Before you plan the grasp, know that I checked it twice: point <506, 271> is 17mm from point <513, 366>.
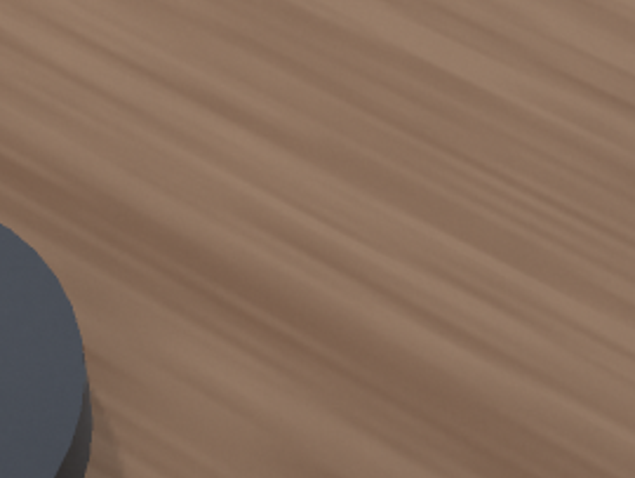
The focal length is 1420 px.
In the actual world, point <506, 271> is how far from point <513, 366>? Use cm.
1.7 cm.
